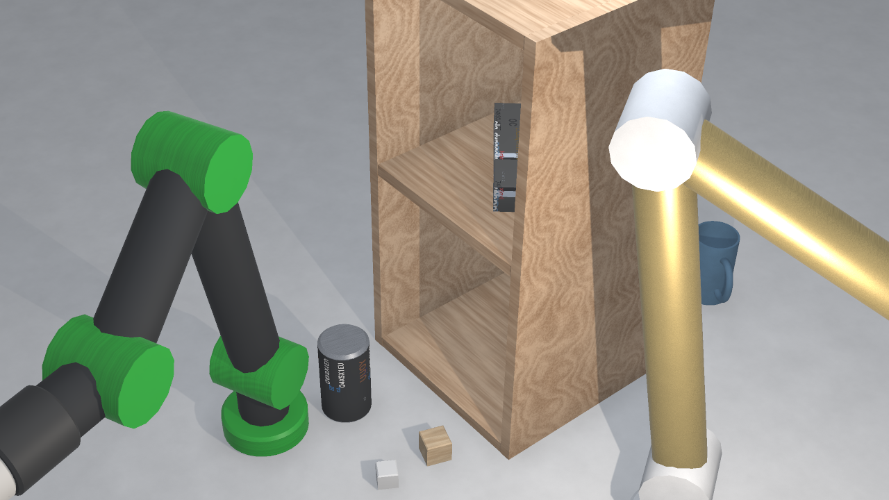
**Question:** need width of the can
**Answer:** Something like 0.06 m.

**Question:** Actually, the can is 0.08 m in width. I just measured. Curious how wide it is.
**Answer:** 0.08 m

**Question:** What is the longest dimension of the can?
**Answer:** It's 0.17 m long.

